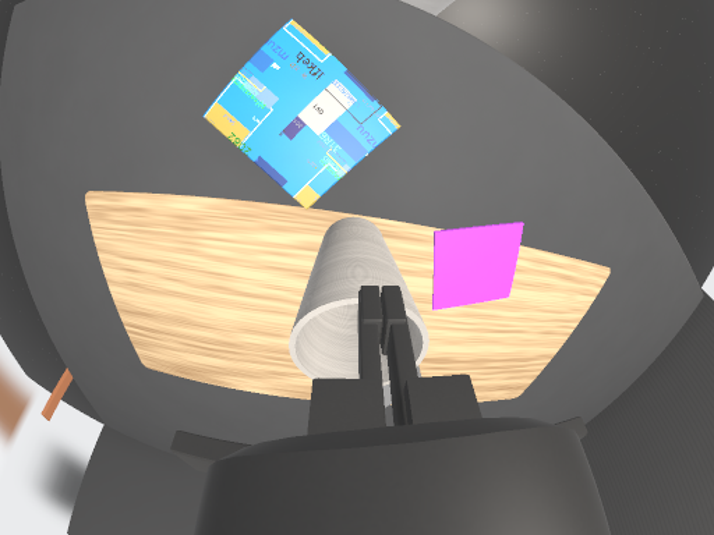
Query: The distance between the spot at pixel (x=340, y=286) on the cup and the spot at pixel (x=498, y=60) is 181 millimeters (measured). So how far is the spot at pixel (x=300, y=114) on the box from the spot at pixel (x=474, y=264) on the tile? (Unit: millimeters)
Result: 177
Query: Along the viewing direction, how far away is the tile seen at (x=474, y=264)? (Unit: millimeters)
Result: 227
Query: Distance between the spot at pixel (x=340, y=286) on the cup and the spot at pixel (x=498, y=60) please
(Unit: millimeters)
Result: 181
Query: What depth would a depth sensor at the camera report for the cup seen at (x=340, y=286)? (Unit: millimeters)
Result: 121
